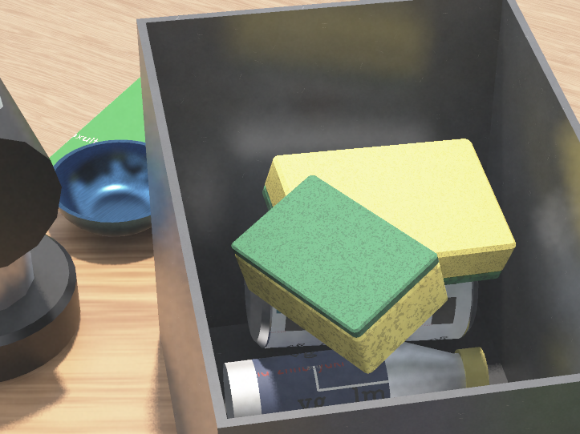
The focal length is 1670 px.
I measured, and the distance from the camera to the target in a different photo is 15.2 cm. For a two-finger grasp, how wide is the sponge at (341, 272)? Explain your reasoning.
Depth ≈ 78.2 cm
Edges: (300, 326), (379, 216)
Span in pixels = sqrt((379 - 300)^2 + (326 - 216)^2) = 135 px
True span = depth * span in pixels / focal length = 78.2 * 135 / 1670 = 6.3 cm
